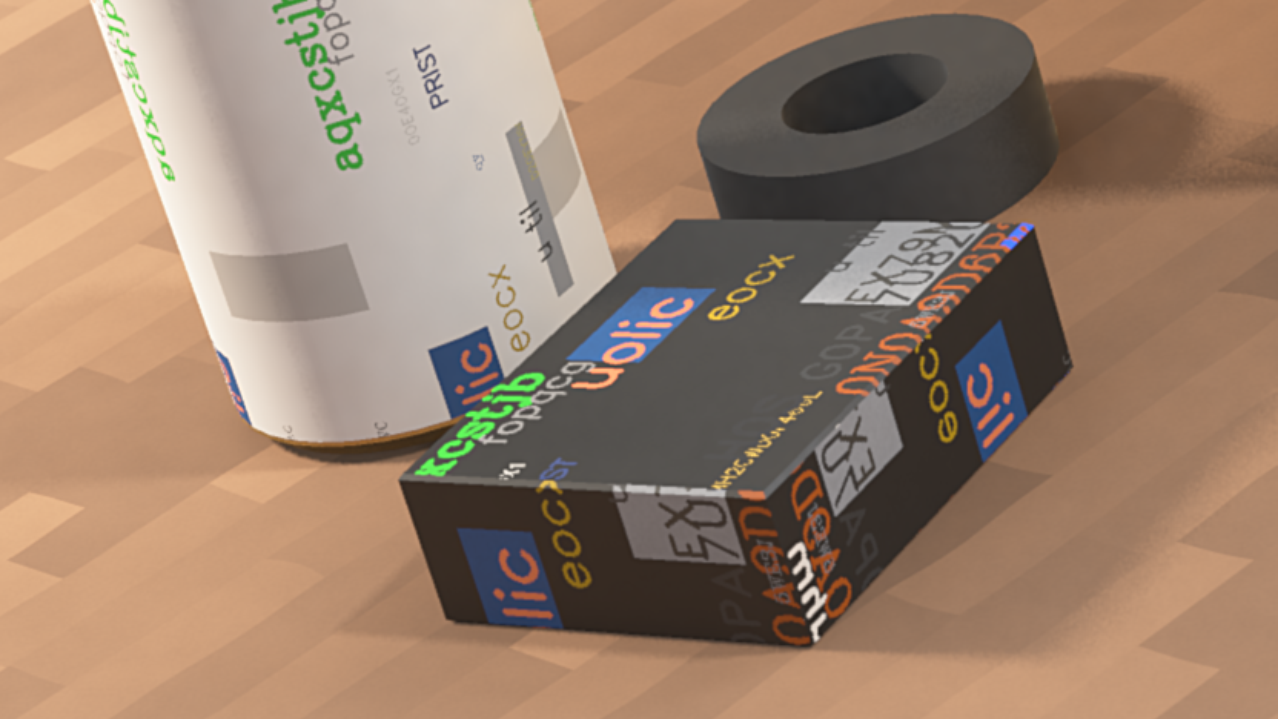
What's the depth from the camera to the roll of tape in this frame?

about 100.2 cm

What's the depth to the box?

about 88.7 cm

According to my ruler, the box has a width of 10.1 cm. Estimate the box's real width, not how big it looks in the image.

10.1 cm

